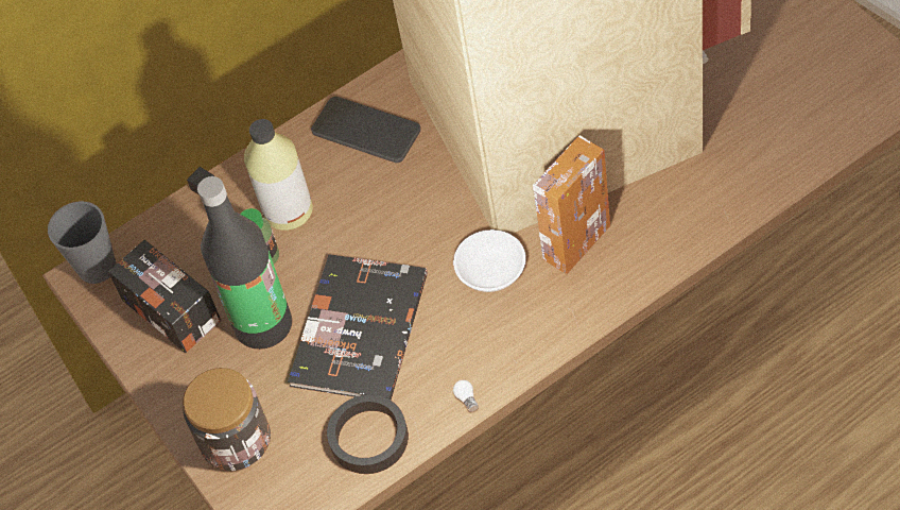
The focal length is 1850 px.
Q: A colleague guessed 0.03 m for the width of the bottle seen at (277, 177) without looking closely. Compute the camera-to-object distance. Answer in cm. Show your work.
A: Actual size ≈ 6.5 cm
Opposite edges: (252, 182), (300, 166)
Size in the image = √((300 - 252)² + (182 - 166)²) = 51 px
Depth = focal length × actual size / size in the image = 1850 × 6.5 / 51 = 235.8 cm
